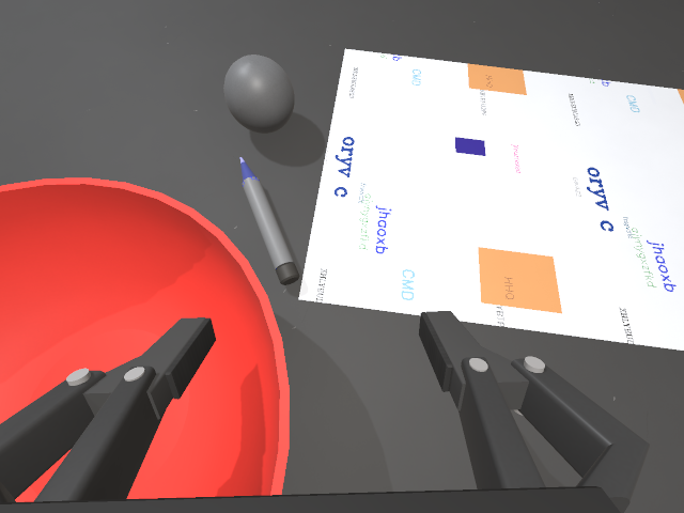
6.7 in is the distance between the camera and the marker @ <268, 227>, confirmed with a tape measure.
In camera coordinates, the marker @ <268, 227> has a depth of 6.7 in.
